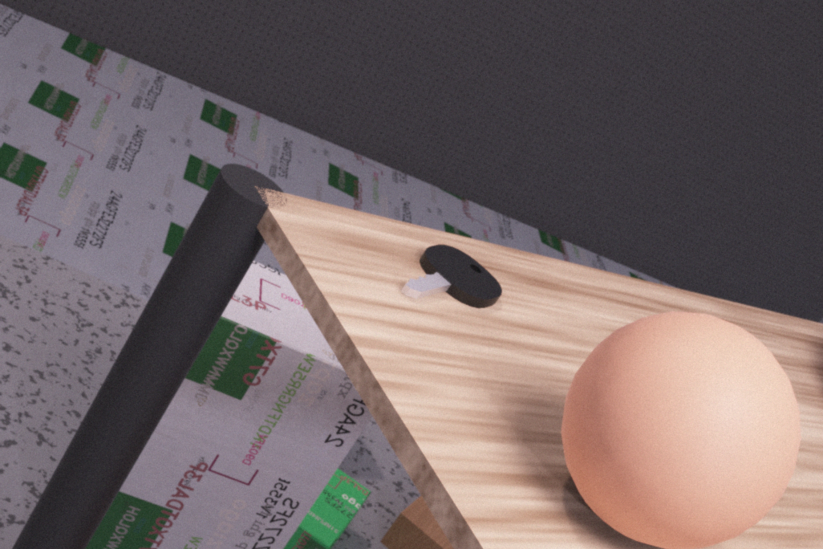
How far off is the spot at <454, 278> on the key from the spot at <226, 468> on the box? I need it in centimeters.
~25.4 cm.
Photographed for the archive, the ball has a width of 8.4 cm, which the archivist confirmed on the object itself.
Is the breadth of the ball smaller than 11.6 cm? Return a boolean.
True
